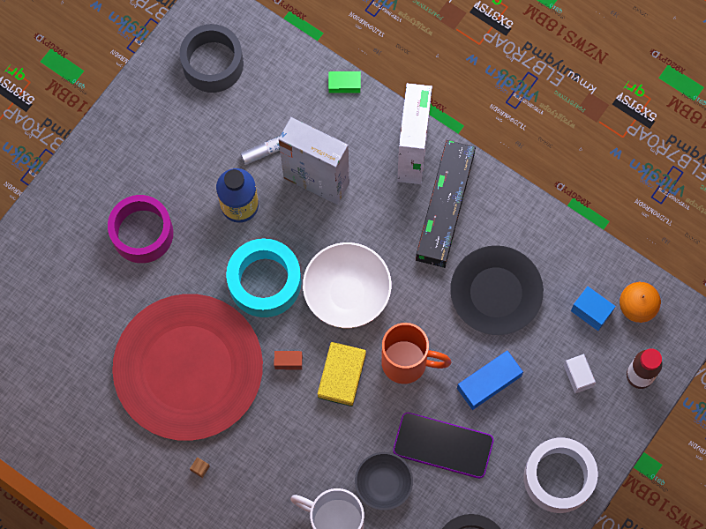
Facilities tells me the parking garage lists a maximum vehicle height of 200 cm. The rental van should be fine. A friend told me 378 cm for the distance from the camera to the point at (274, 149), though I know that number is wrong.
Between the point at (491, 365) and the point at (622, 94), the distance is 99 cm.
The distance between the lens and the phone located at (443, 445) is 270 cm.
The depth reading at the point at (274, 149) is 282 cm.
